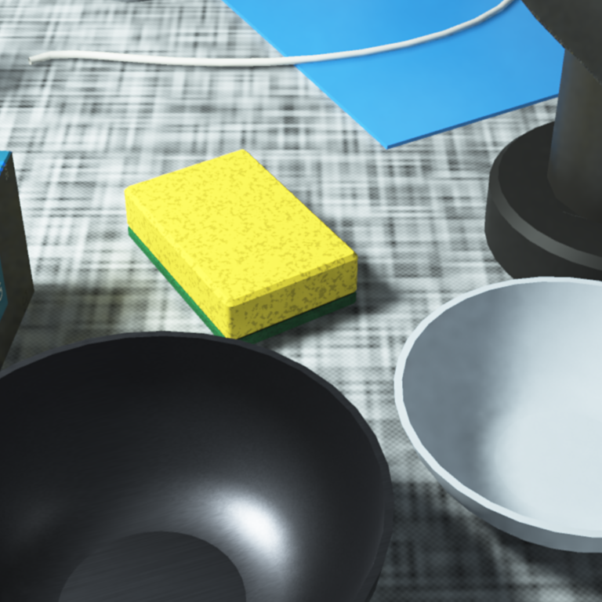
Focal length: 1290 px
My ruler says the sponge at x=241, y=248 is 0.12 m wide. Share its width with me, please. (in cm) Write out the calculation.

Physical span ≈ 12.0 cm (given)
So the width is 12.0 cm.
